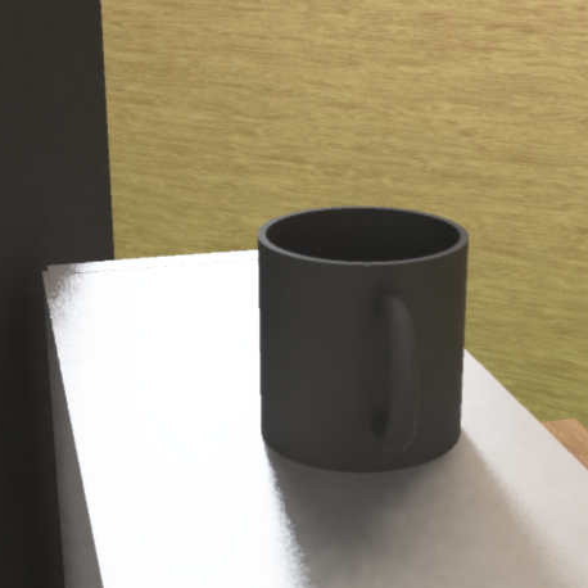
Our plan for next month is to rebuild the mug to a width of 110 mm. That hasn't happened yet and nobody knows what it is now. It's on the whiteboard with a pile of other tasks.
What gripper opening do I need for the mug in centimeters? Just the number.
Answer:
7.8
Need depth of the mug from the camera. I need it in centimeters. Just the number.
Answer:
46.6
